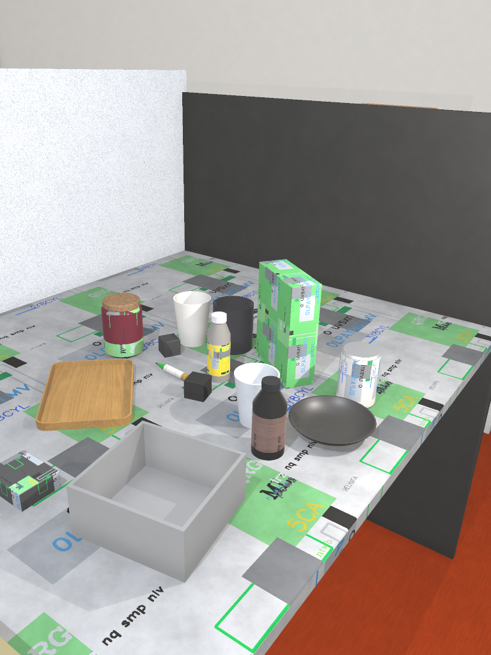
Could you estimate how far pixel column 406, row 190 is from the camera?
147.2 cm

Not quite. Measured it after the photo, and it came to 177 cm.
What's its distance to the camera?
177 cm

